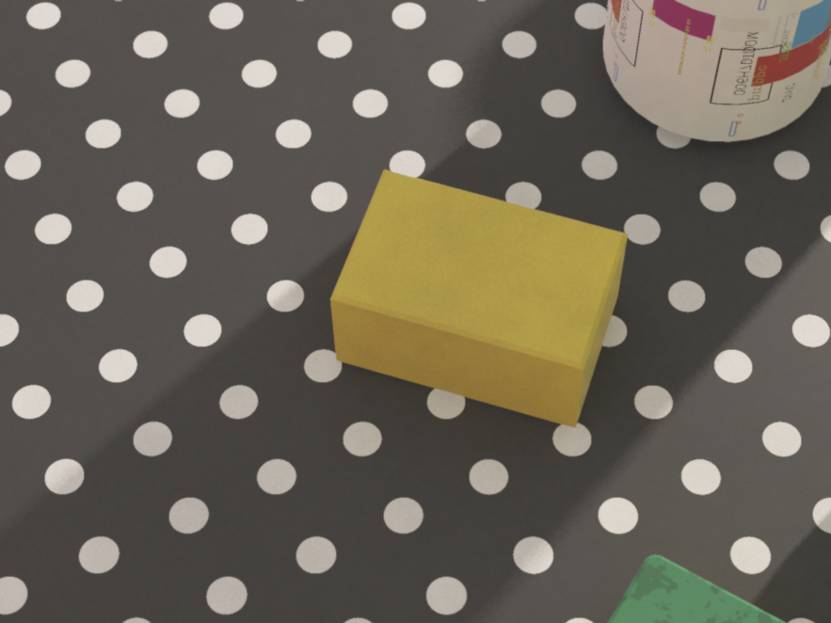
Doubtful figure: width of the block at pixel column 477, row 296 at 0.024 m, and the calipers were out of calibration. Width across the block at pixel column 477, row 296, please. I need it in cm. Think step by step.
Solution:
Distance ≈ 46.5 cm
Opposite edges: (347, 259), (605, 332)
Apparent span = √((605 - 347)² + (332 - 259)²) = 268 px
Focal length ≈ 1820 px
Physical span = distance × apparent span / focal length = 46.5 × 268 / 1820 = 6.8 cm
